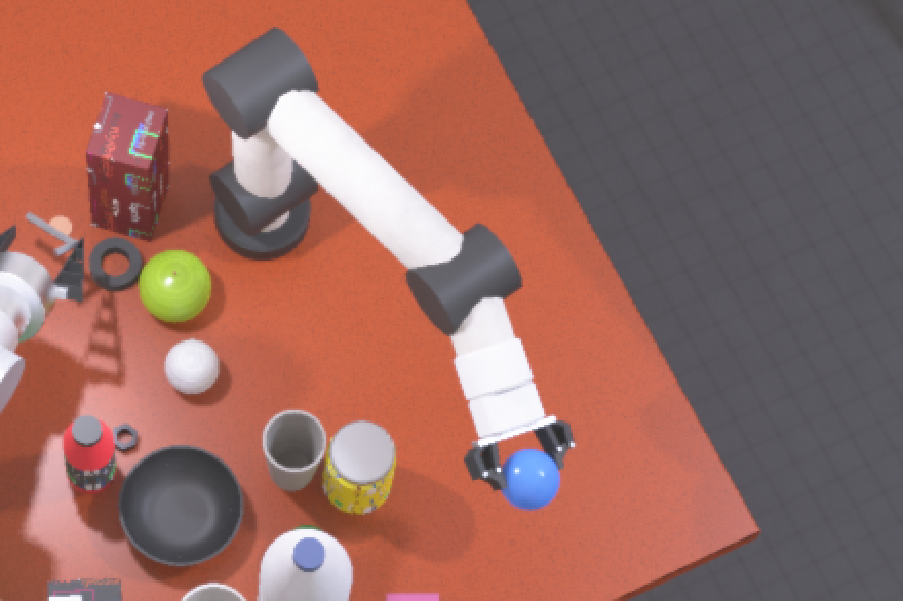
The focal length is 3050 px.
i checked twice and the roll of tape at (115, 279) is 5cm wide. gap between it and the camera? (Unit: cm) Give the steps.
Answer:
Real size: about 5.0 cm (given)
Edge pixels: (89, 264), (140, 264)
Size in pixels = 140 - 89 = 51 px
Distance from the camera = focal length * real size / size in pixels = 3050 * 5.0 / 51 = 299.0 cm
